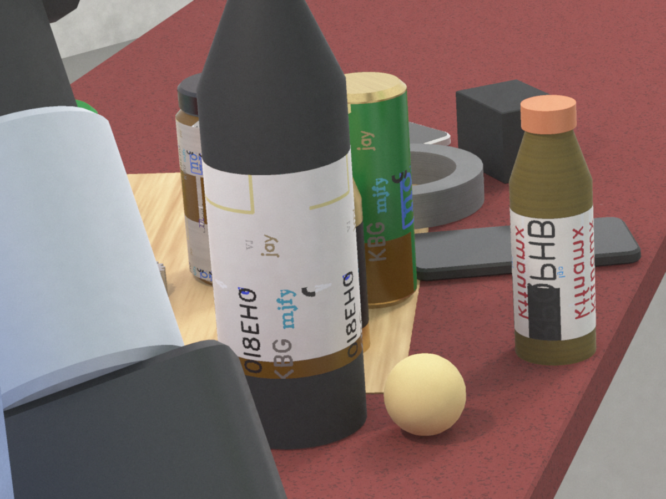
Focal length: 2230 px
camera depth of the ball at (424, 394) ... 1.14 metres
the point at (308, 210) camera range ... 1.11 metres
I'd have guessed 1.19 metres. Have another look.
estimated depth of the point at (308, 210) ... 1.11 metres
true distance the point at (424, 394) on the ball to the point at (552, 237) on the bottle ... 0.13 metres
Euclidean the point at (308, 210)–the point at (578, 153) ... 0.18 metres
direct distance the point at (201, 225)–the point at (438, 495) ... 0.33 metres
